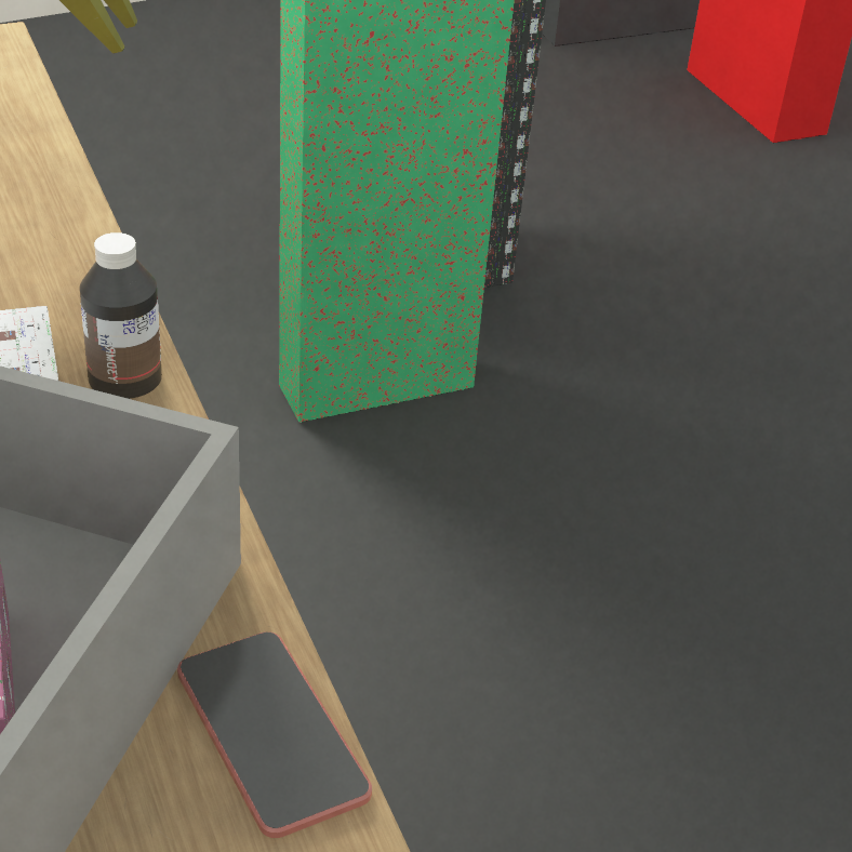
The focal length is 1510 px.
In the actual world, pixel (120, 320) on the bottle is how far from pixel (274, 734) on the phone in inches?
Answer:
14.4 inches
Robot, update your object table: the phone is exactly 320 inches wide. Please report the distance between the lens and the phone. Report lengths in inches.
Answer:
35.8 inches
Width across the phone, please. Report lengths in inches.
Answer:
About 2.8 inches, going by the photo. Is 320 inches a typo?
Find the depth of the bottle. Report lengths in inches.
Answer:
44.4 inches
